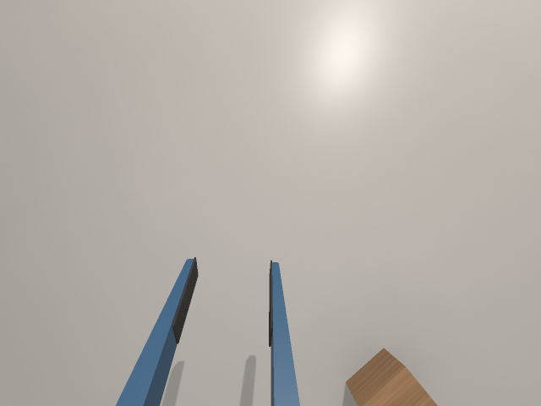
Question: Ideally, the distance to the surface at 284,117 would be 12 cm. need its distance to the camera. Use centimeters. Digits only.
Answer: 16.2

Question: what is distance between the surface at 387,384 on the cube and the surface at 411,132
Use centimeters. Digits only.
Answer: 12.8

